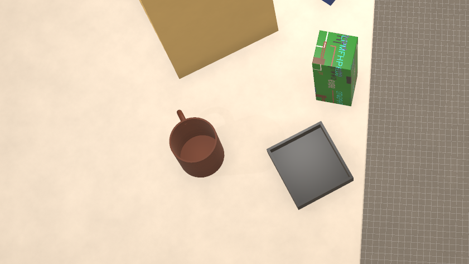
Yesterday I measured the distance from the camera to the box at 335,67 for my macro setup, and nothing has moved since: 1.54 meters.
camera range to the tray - 1.66 meters
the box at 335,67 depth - 1.54 meters
